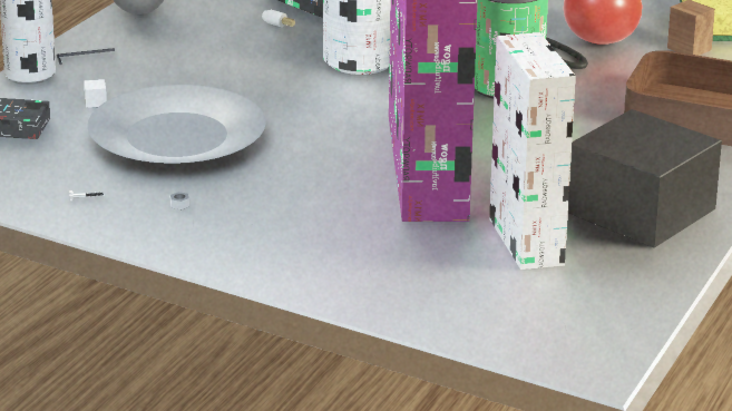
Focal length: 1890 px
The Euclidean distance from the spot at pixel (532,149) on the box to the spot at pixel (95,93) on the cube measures 1.7 feet.
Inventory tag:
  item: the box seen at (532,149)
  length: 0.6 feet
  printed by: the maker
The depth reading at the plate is 5.6 feet.
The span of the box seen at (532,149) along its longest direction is 0.6 feet.
